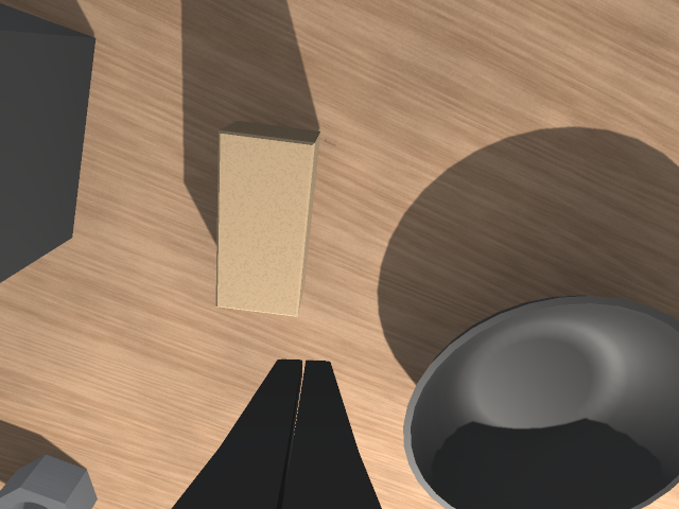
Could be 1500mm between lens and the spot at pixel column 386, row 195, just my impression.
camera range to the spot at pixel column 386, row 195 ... 177mm
